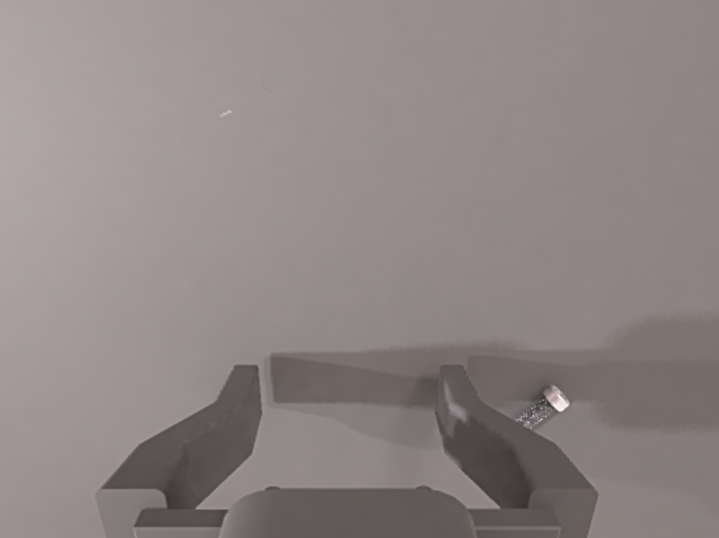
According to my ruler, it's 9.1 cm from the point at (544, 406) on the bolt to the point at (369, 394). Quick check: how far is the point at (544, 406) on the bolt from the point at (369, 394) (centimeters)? 9.1 cm
